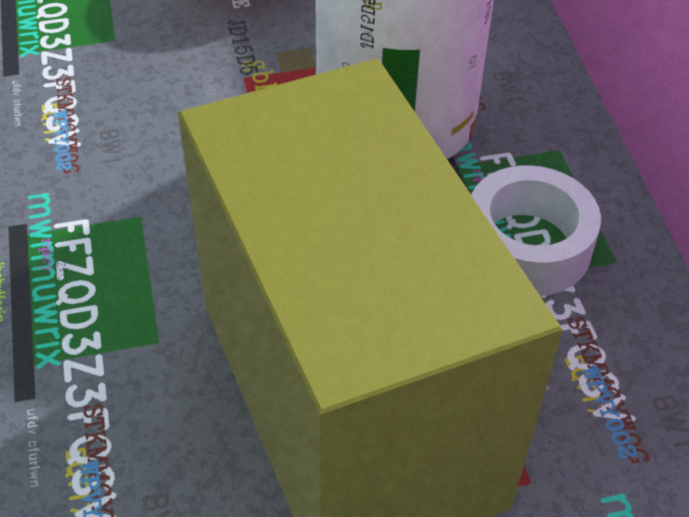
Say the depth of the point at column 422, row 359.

250 mm

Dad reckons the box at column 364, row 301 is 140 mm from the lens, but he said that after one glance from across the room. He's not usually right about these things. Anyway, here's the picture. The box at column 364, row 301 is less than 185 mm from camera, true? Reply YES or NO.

NO

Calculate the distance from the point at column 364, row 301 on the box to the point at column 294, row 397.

30 mm

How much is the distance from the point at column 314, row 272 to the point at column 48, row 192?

185 mm

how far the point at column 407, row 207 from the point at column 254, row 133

50 mm

